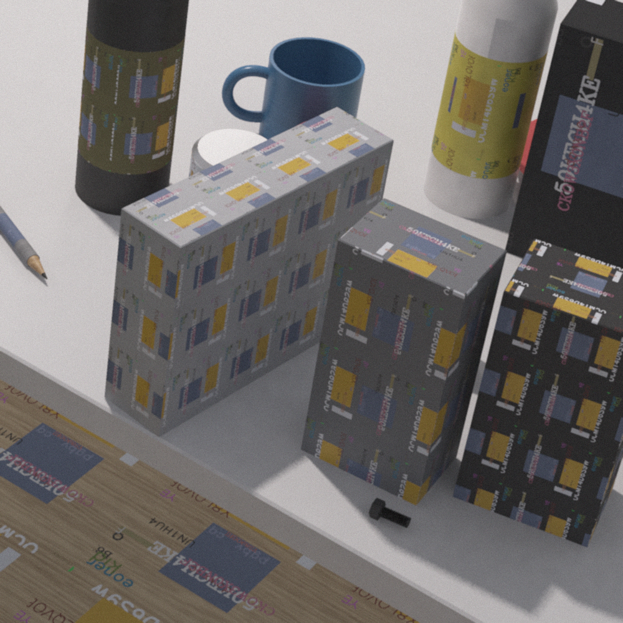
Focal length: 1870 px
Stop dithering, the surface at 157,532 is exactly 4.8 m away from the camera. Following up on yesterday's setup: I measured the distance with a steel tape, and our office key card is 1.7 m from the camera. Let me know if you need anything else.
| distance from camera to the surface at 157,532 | 4.8 m |
